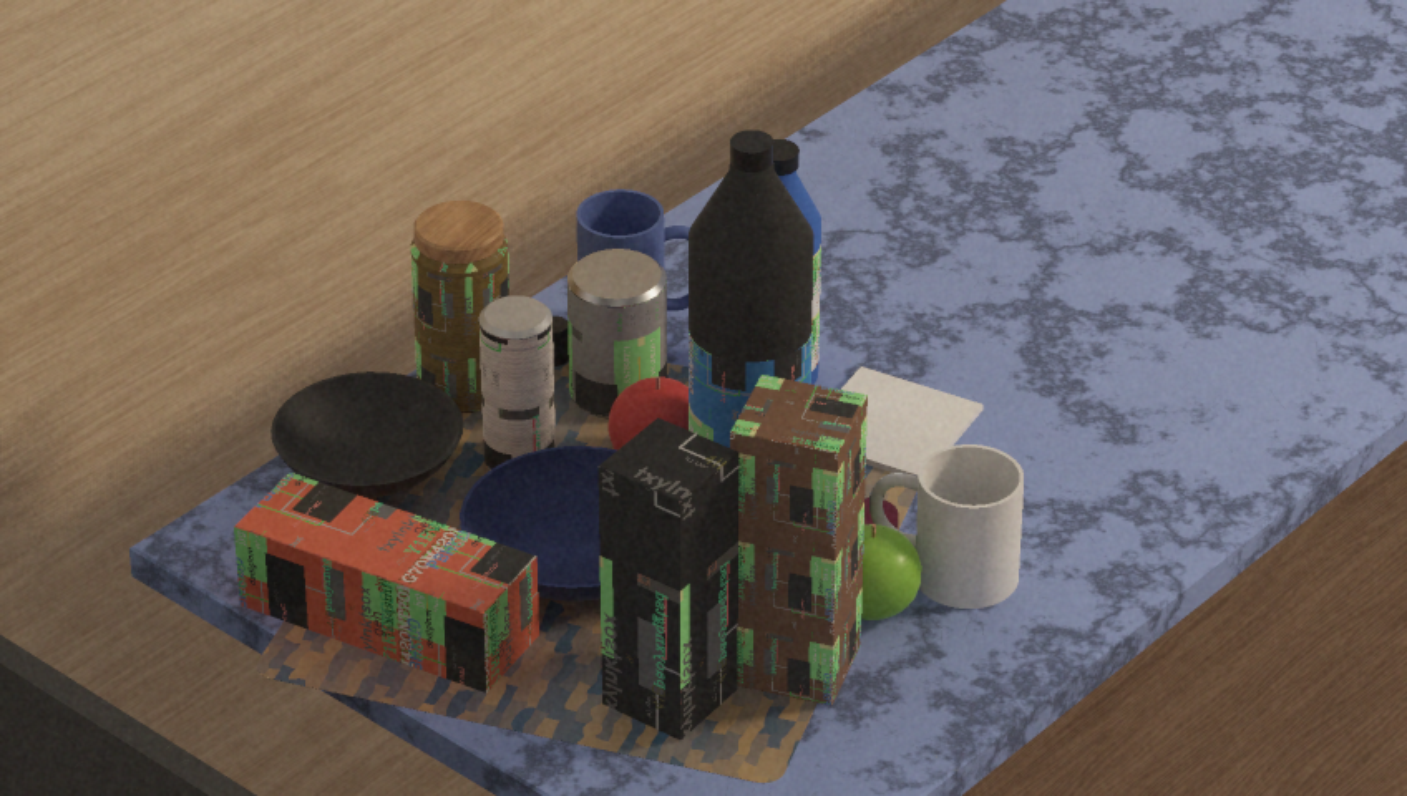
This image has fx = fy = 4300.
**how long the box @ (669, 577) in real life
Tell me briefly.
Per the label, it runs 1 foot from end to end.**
It's 1 foot long.

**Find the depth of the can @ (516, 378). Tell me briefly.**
The camera is 14.1 feet from the can @ (516, 378).

